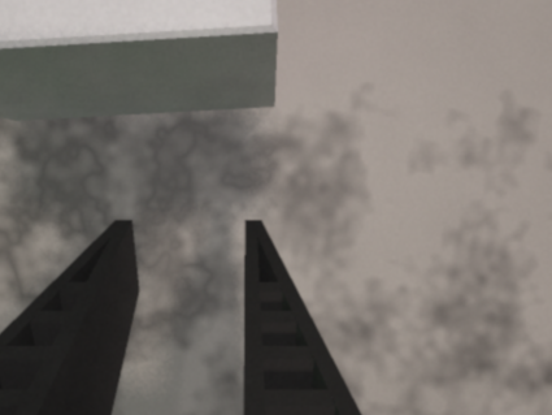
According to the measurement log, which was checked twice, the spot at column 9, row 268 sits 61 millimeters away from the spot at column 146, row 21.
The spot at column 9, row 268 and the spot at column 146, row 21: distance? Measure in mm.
61 millimetres

